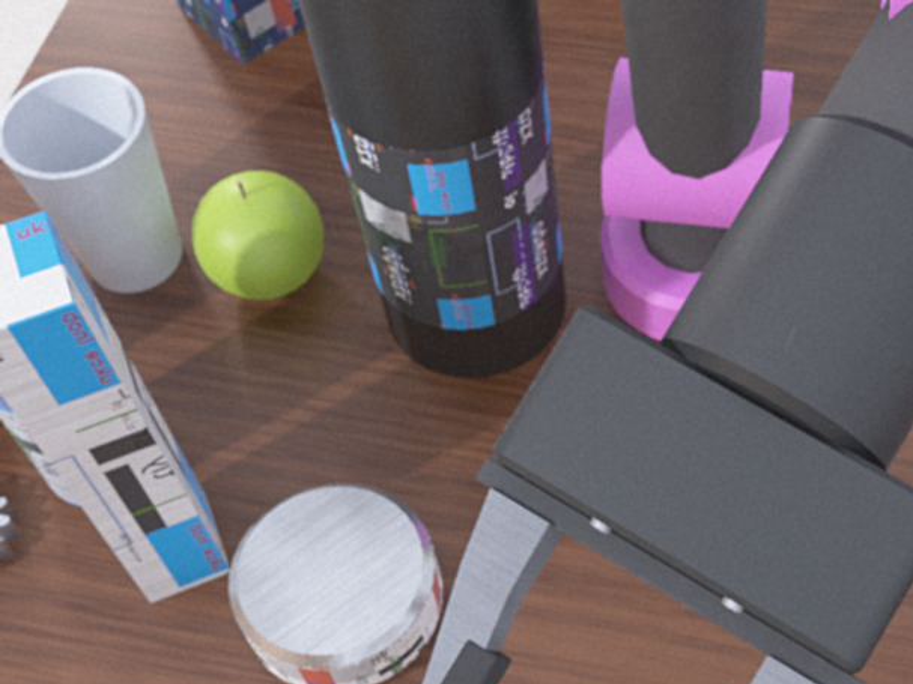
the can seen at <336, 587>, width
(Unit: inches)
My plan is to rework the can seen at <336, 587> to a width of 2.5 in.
3.3 in.
